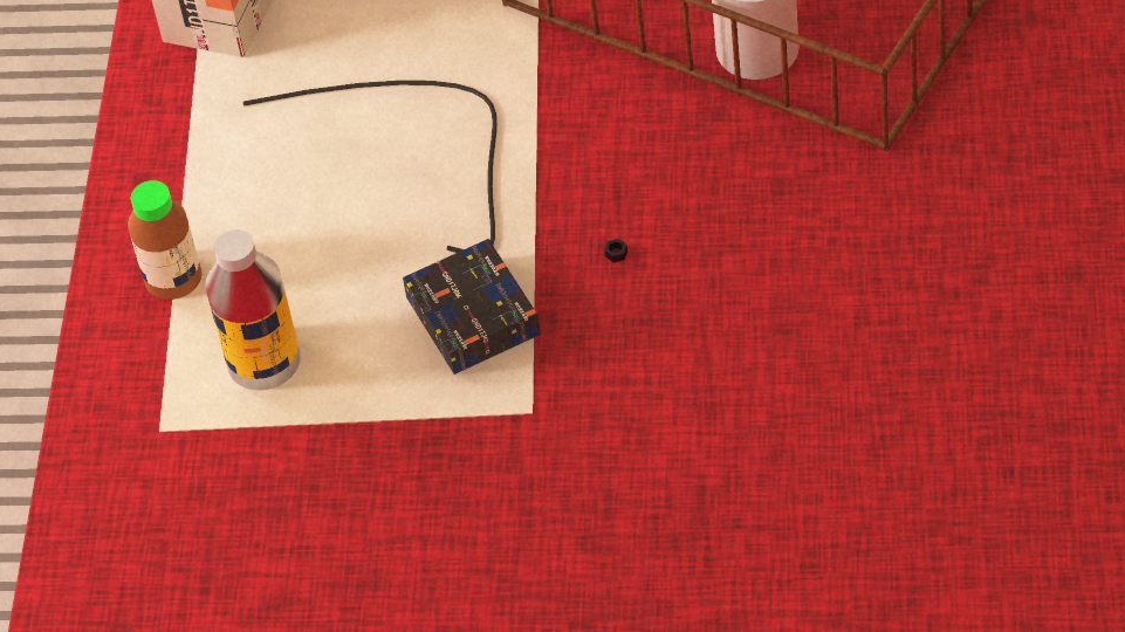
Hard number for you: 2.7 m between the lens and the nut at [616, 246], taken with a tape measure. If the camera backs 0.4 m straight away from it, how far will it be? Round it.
That would be 3.1 m.

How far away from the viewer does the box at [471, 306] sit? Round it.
The depth is 2.6 m.

